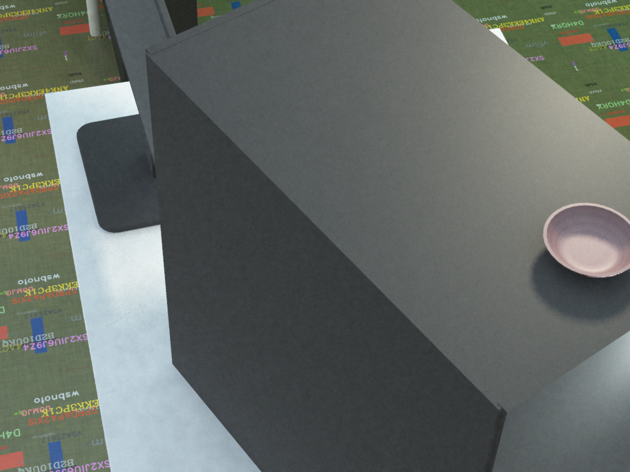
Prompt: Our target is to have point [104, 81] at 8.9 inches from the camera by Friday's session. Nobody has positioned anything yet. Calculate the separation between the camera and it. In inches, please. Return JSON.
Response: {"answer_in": 127.3}

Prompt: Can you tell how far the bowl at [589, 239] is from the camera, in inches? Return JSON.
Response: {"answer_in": 44.4}

